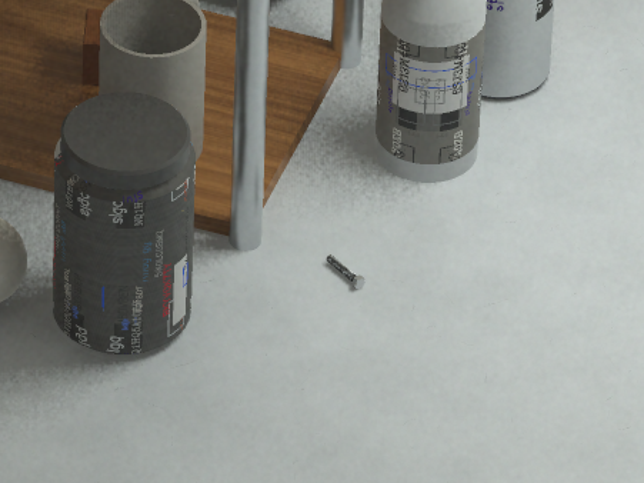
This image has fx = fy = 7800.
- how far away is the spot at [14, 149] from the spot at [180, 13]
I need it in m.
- 0.14 metres
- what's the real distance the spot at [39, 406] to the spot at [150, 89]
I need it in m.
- 0.23 metres
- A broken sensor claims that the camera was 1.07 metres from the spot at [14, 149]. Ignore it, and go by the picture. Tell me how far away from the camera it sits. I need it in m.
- 4.87 metres
